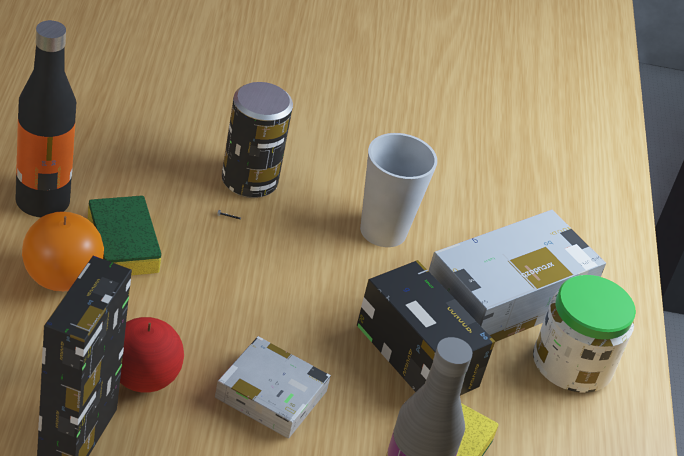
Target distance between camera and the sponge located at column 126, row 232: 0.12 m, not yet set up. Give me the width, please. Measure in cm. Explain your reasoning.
Distance: about 162.2 cm
Edge pixels: (102, 242), (153, 227)
Span in pixels = sqrt((153 - 102)^2 + (242 - 227)^2) = 53 px
Focal length: about 1530 px
Physical span = distance * span in pixels / focal length = 162.2 * 53 / 1530 = 5.6 cm
